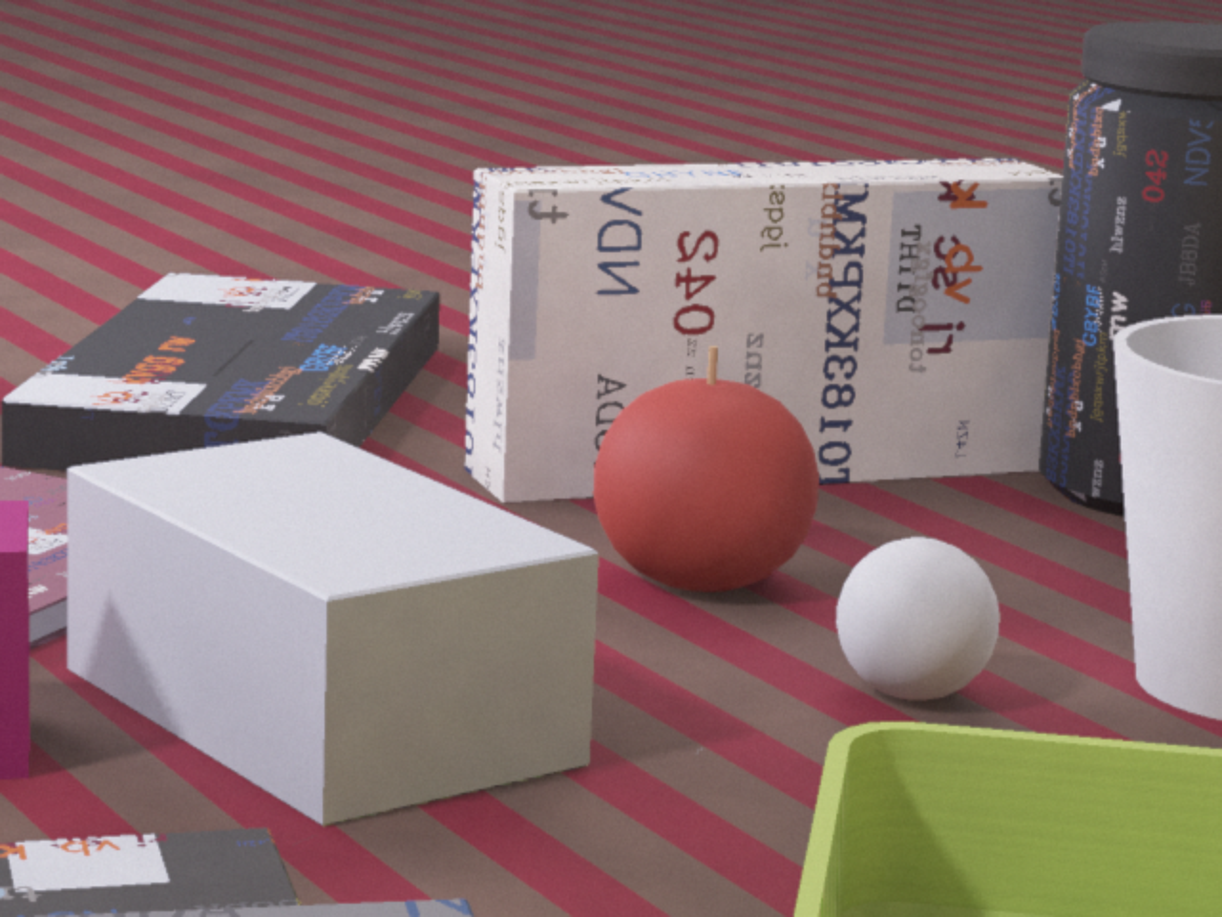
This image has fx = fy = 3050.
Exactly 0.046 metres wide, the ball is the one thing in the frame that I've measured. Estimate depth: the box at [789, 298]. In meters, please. 1.088 metres
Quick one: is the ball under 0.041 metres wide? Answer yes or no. no
